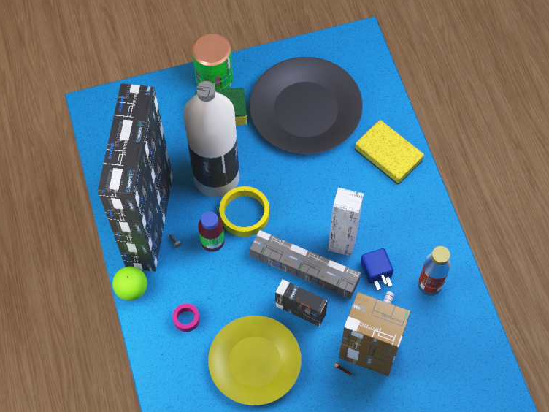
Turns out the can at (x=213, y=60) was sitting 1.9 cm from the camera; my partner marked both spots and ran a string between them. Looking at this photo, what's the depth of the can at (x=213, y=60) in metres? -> 1.9 cm can't be right. It looks like about 1.92 m.
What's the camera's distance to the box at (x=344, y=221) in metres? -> 1.74 m.
